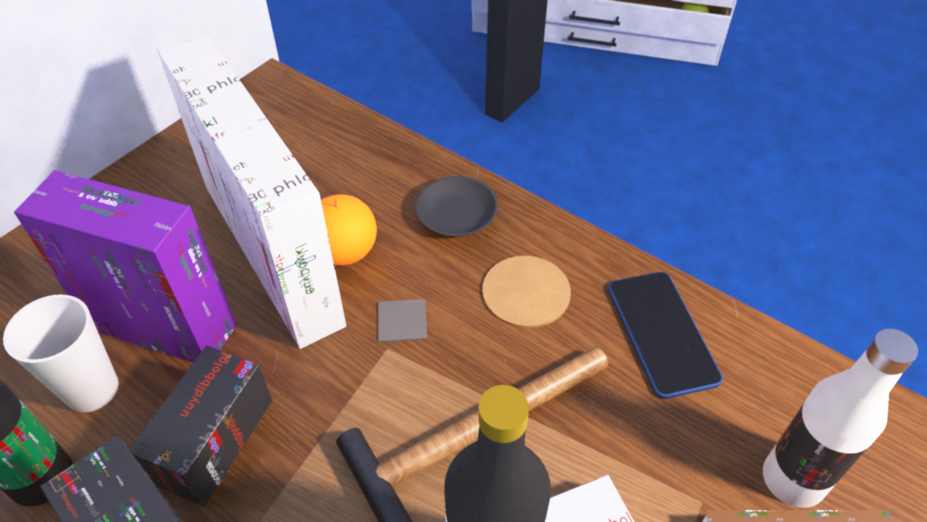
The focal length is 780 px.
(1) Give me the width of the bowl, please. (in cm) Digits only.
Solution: 10
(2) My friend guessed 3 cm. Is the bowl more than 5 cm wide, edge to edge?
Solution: yes
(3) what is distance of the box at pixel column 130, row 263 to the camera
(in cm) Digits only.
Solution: 72
